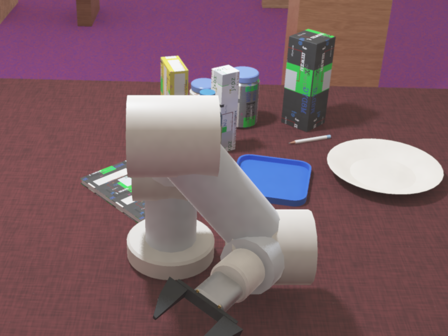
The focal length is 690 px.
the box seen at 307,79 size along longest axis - 22 centimetres
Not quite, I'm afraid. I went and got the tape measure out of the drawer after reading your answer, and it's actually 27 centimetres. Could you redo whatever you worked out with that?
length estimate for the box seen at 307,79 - 27 centimetres
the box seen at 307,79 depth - 185 centimetres
